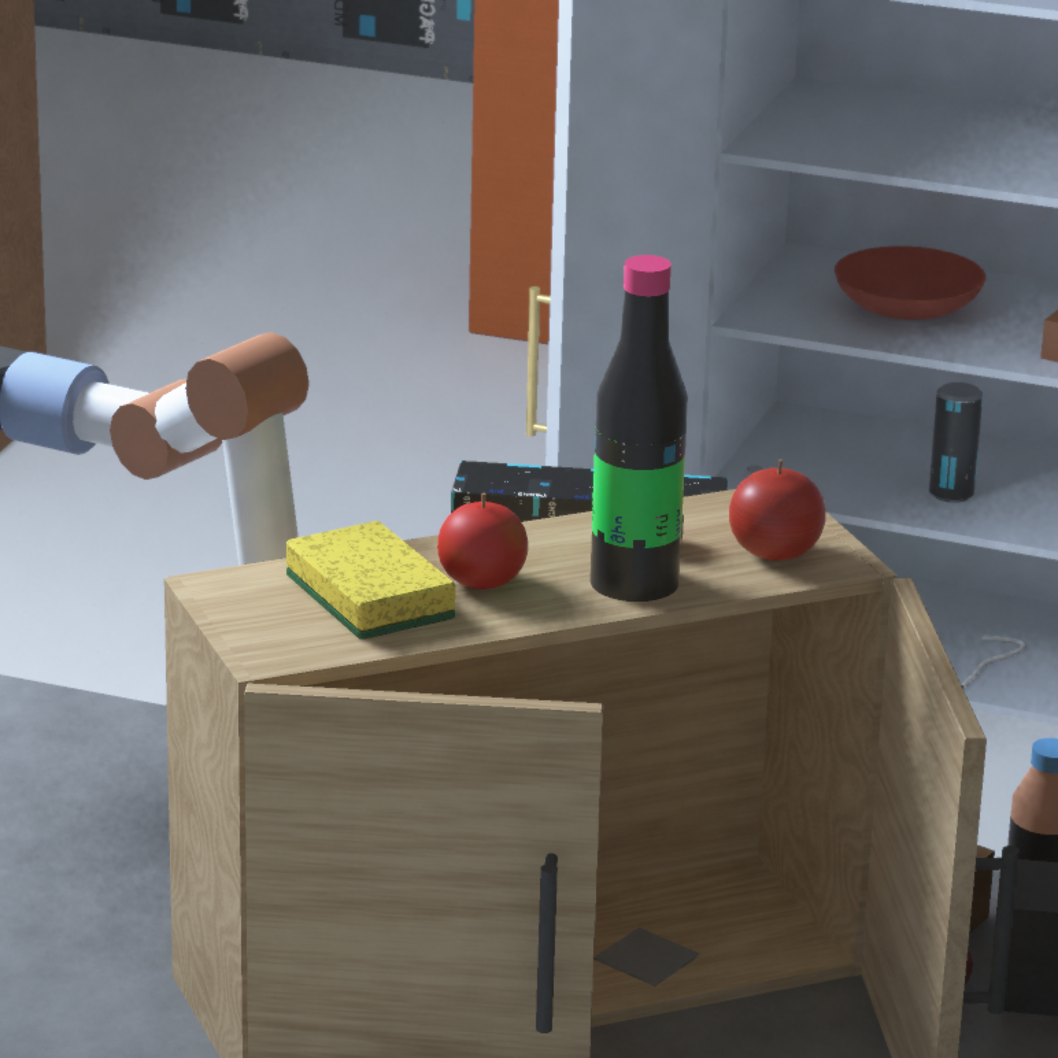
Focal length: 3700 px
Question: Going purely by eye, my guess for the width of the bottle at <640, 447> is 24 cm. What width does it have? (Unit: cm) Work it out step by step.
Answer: Distance ≈ 243.7 cm
Edge pixels: (595, 426), (685, 430)
Size in the image = sqrt((685 - 595)^2 + (430 - 426)^2) = 90 px
True size = distance * size in the image / focal length = 243.7 * 90 / 3700 = 5.9 cm
